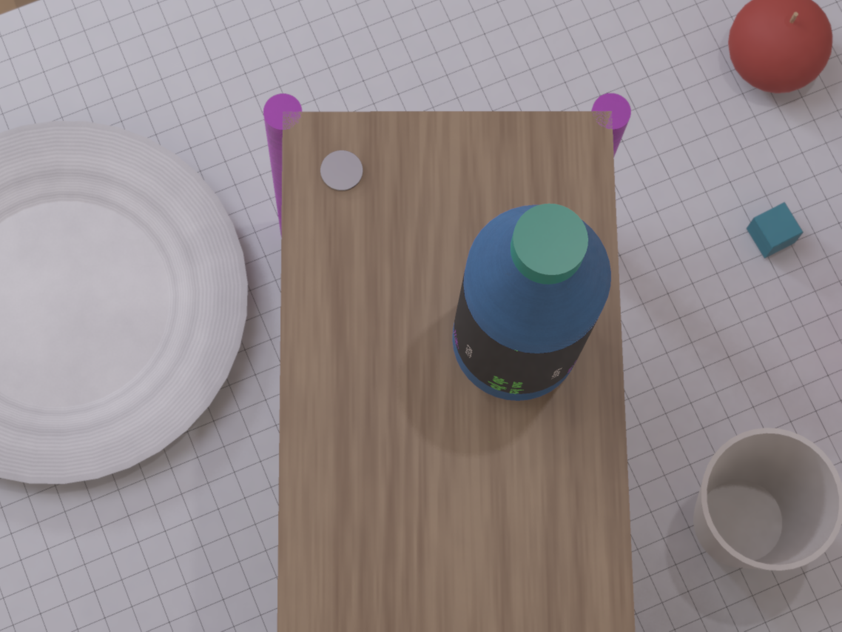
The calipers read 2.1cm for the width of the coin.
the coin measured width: 2.1cm.
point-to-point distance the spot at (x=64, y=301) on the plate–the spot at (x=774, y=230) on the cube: 43.8cm.
